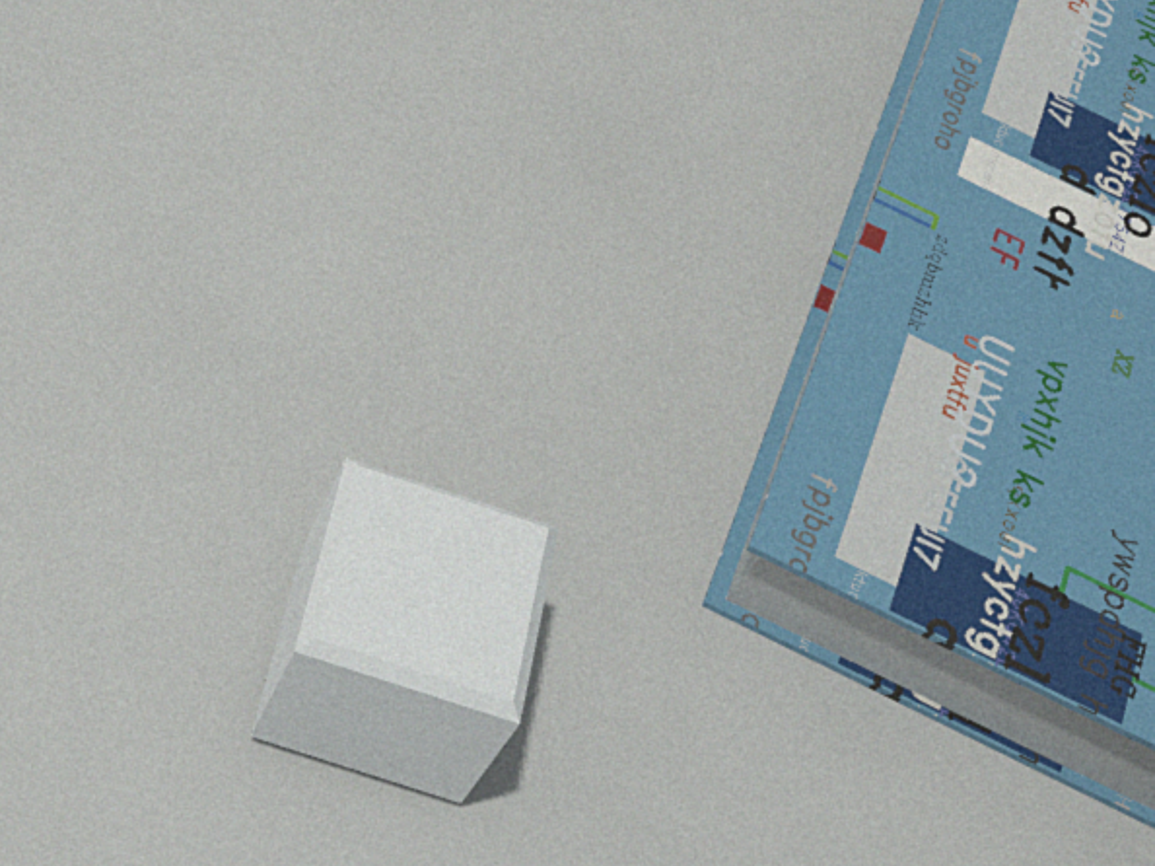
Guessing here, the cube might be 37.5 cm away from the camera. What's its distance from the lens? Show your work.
True span ≈ 2.5 cm
Opposite edges: (289, 594), (529, 670)
Apparent span = √((529 − 289)² + (670 − 594)²) = 252 px
Focal length ≈ 2350 px
Depth = focal length × true span / apparent span = 2350 × 2.5 / 252 = 23.3 cm
